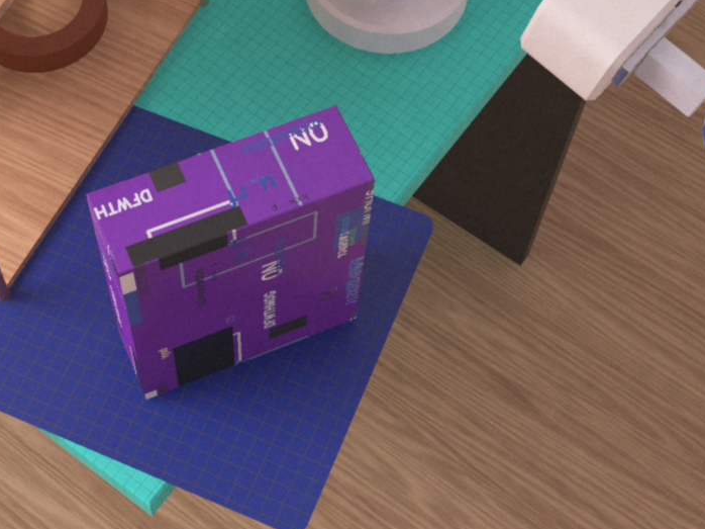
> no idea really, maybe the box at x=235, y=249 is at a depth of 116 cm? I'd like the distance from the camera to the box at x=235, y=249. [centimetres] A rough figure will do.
approx. 85 cm
